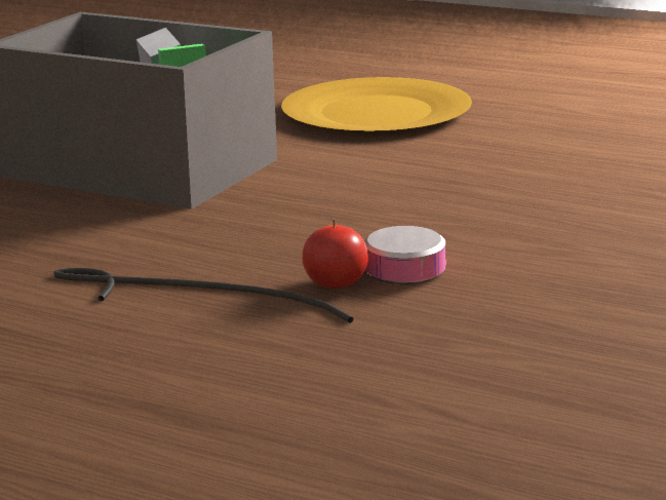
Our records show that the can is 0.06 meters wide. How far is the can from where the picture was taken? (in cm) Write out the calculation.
True span = 6.0 cm (given)
Edges: (367, 255), (444, 255)
Span in pixels = 444 − 367 = 77 px
Focal length ≈ 1510 px
Distance from the camera = focal length × true span / span in pixels = 1510 × 6.0 / 77 = 117.7 cm
